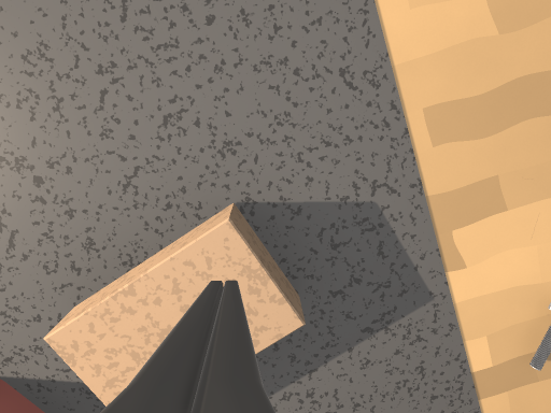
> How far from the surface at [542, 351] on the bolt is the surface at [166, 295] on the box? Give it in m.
0.203
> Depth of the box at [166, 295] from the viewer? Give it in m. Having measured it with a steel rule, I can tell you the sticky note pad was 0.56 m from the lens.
0.162
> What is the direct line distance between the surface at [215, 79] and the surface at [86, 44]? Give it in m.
0.059
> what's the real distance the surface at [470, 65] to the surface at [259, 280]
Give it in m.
0.141
